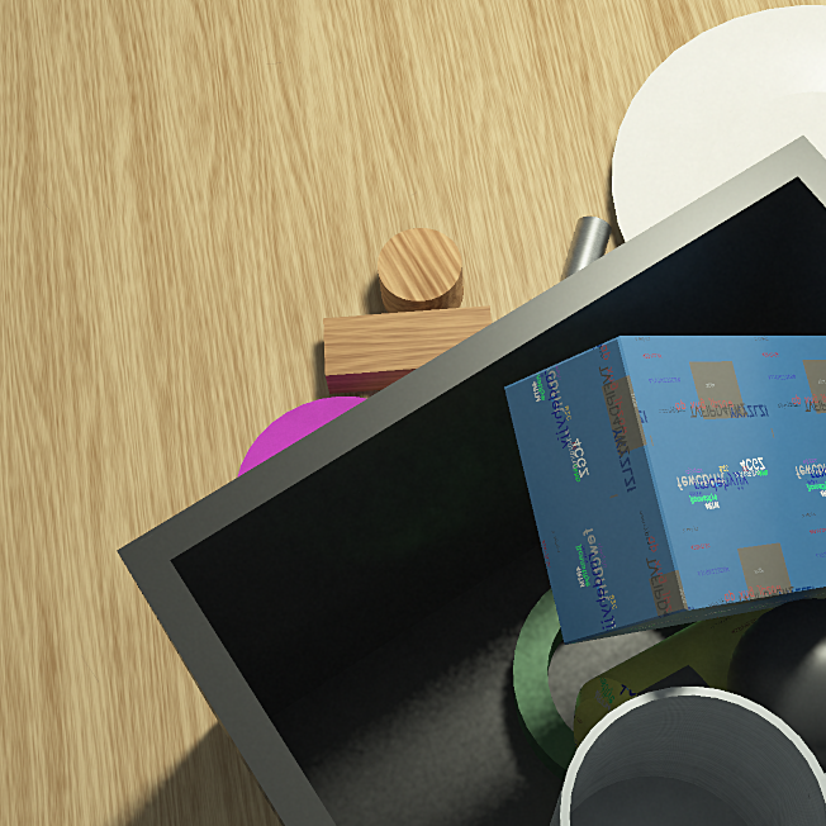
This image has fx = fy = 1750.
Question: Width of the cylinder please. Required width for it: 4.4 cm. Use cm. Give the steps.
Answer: Distance ≈ 86.9 cm
Opposite edges: (378, 272), (461, 266)
Span in the image = sqrt((461 - 378)^2 + (272 - 266)^2) = 83 px
Physical span = distance * span in the image / focal length = 86.9 * 83 / 1750 = 4.1 cm
